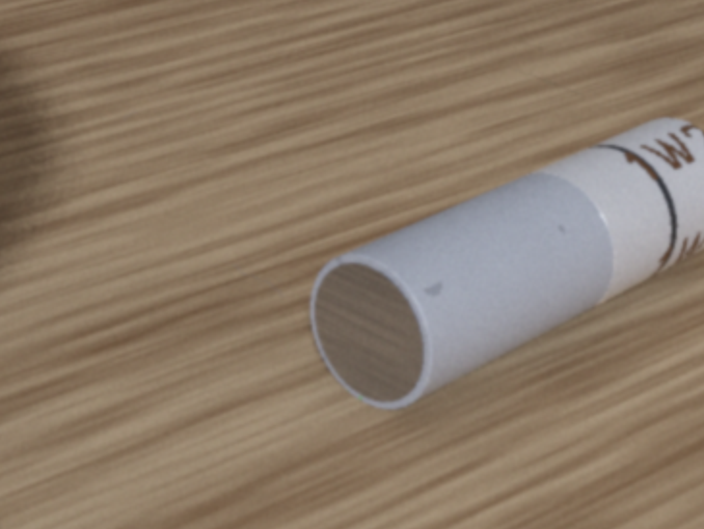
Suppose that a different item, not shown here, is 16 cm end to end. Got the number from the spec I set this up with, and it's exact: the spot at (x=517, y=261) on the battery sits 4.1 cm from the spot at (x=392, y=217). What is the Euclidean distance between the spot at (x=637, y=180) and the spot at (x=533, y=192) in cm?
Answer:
The Euclidean distance from the spot at (x=637, y=180) to the spot at (x=533, y=192) measures 1.4 cm.
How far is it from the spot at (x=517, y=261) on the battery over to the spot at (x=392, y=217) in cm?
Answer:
Measured in 3D, the distance from the spot at (x=517, y=261) on the battery to the spot at (x=392, y=217) is 4.1 cm.
